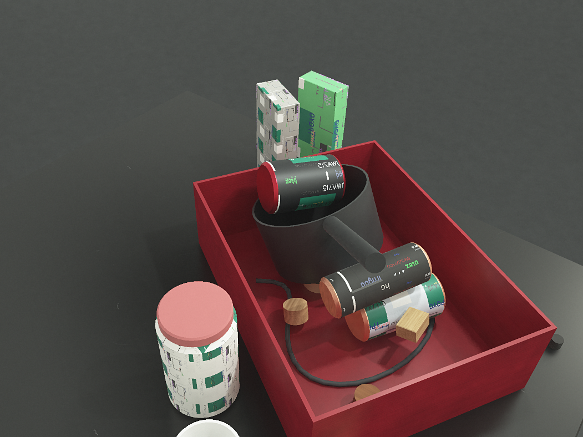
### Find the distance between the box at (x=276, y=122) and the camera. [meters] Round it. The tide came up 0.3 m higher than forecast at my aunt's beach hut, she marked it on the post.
I'd say 0.88 m.

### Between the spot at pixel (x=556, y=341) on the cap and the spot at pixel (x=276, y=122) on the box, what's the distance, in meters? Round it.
I get 0.5 m.

